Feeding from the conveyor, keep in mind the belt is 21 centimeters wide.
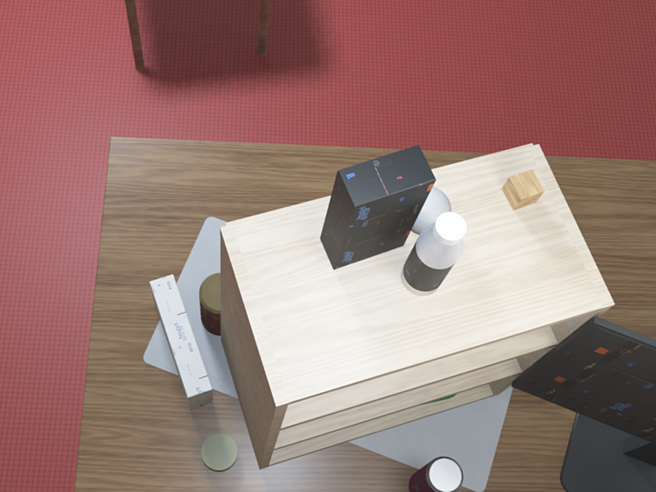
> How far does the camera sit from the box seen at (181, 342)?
roughly 130.8 centimeters
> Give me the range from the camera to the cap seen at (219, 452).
roughly 132.1 centimeters
